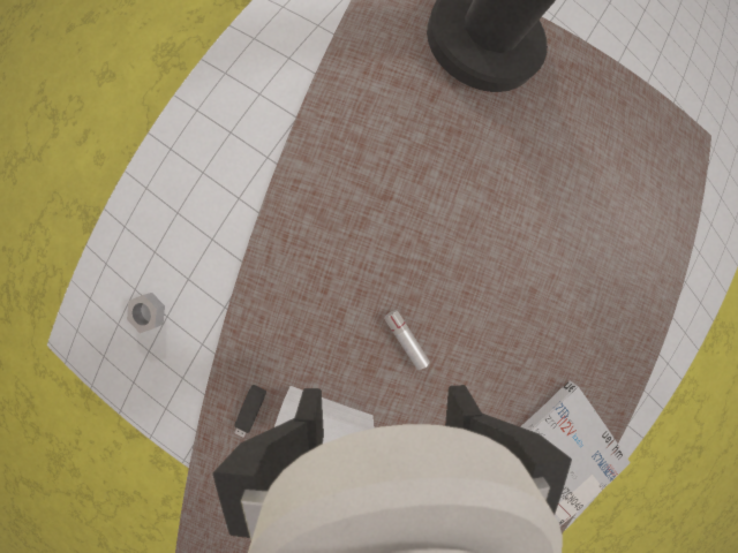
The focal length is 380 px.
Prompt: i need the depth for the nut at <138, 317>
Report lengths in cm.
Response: 25.2 centimetres

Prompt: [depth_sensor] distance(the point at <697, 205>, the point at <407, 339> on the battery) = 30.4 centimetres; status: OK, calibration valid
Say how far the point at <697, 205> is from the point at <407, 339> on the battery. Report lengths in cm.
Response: 30.4 centimetres

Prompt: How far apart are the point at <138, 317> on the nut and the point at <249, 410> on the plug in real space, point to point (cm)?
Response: 11.1 centimetres

